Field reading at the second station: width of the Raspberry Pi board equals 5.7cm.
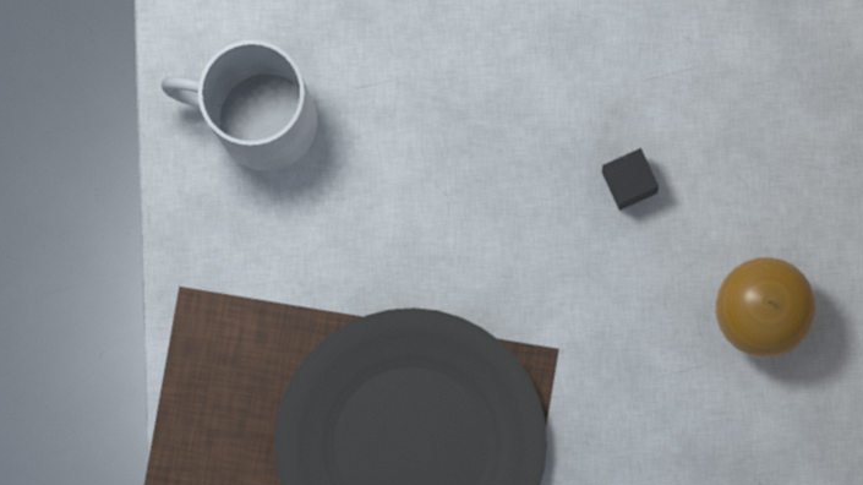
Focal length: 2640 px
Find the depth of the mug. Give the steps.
Physical size: about 10.7 cm
Endpoints: (211, 59), (306, 149)
Size in the image = sqrt((306 - 211)^2 + (149 - 59)^2) = 131 px
Depth = focal length * physical size / size in the image = 2640 * 10.7 / 131 = 215.6 cm
